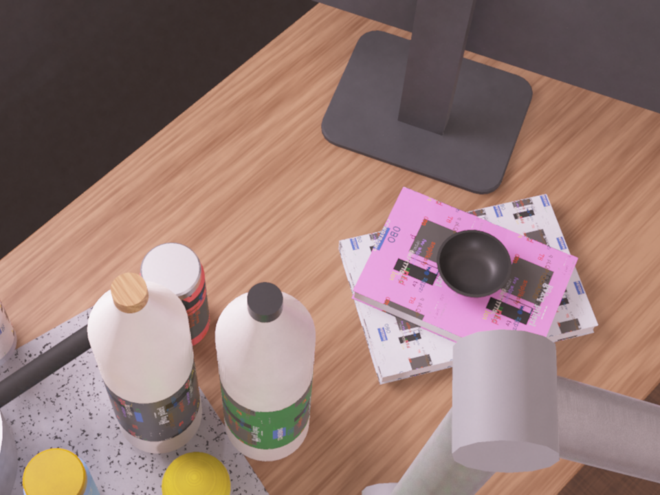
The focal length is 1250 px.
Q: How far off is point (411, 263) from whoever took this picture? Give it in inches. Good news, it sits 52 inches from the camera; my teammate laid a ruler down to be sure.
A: 52 inches
